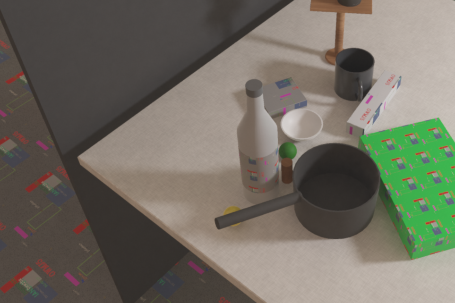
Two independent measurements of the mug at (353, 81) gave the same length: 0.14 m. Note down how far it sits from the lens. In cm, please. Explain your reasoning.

Physical size ≈ 14.0 cm, as given
Endpoints: (350, 100), (356, 47)
Apparent size = √((356 - 350)² + (100 - 47)²) = 53 px
Focal length ≈ 610 px
Distance from the camera = focal length × physical size / apparent size = 610 × 14.0 / 53 = 161.1 cm
